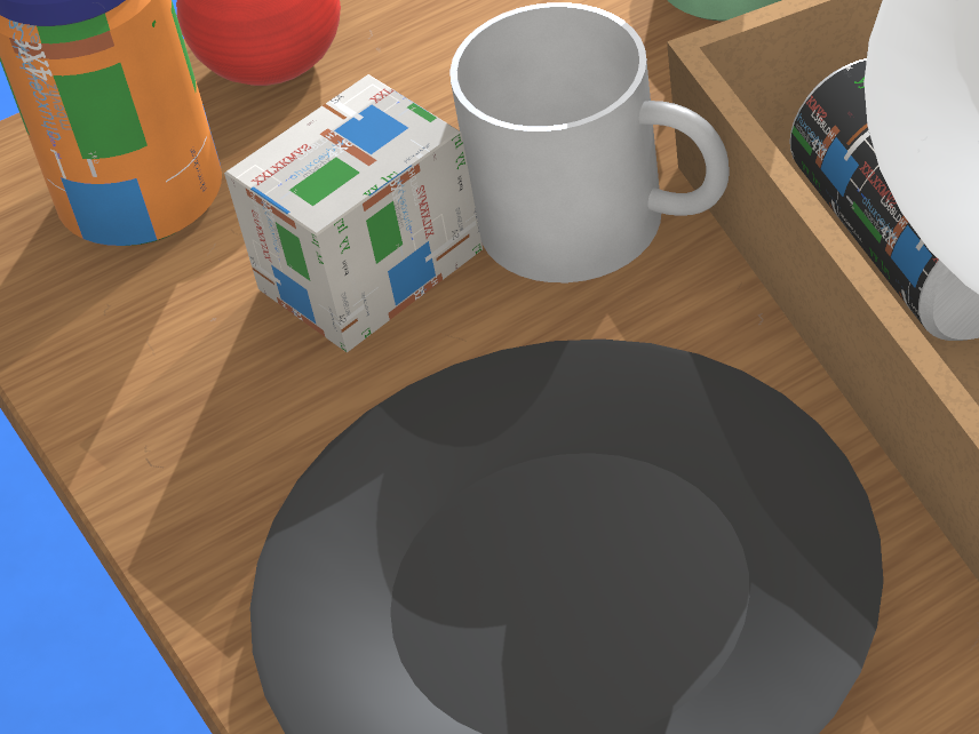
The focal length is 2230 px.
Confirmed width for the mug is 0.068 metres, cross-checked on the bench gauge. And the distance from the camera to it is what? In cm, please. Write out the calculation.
True size = 6.8 cm (your figure)
Endpoints: (473, 199), (647, 81)
Size in pixels = sqrt((647 - 473)**2 + (199 - 81)**2) = 210 px
Distance from the camera = focal length * true size / size in pixels = 2230 * 6.8 / 210 = 72.2 cm
